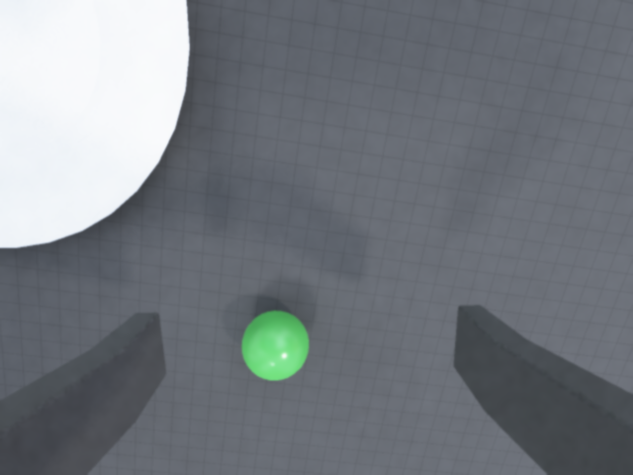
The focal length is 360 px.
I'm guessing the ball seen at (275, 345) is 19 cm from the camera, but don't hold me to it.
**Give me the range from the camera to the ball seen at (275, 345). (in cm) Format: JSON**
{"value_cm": 14.9}

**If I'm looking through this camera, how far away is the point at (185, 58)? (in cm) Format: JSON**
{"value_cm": 13.3}

